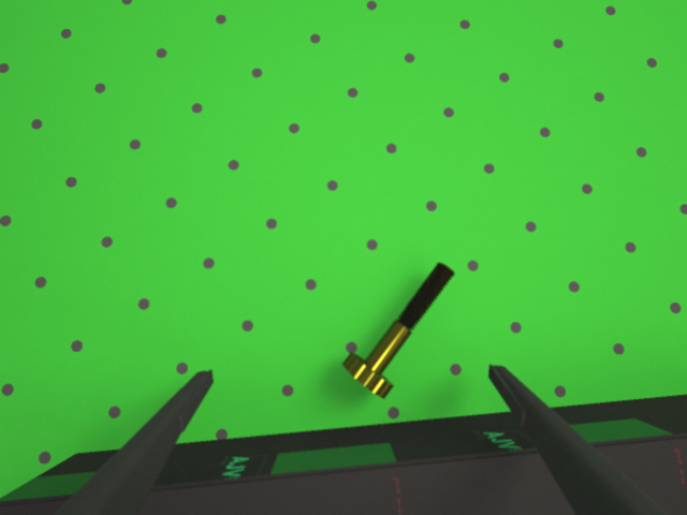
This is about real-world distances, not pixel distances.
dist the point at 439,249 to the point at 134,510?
Approximately 12.3 cm.
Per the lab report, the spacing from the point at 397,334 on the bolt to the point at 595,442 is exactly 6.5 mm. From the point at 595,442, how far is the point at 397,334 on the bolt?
About 6.5 cm, going by the photo. Is 6.5 mm a typo?
